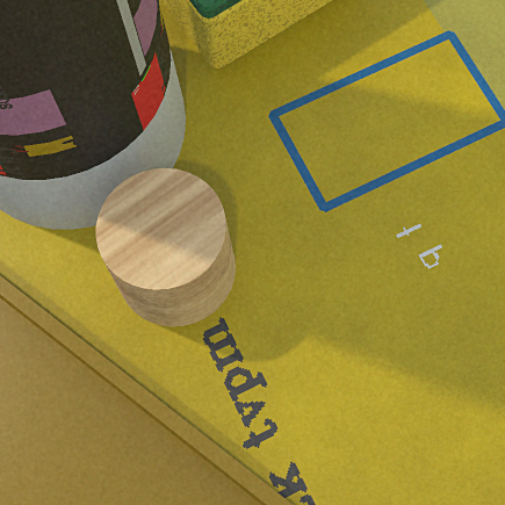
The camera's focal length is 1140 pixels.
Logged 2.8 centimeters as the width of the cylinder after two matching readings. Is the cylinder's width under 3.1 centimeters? Yes.
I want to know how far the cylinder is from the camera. 25.1 centimeters.
